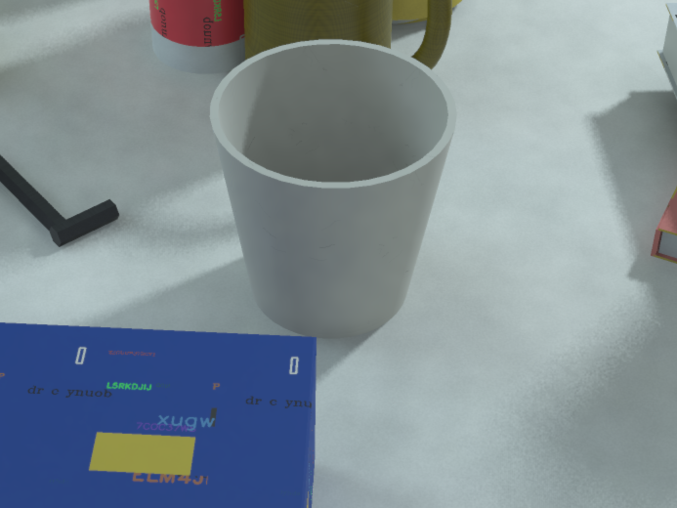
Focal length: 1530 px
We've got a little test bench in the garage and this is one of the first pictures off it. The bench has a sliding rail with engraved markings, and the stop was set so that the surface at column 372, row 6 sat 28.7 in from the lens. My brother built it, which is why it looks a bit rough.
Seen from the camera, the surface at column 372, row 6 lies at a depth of 28.7 in.
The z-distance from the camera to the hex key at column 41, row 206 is 27.4 in.
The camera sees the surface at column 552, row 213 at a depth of 28.1 in.
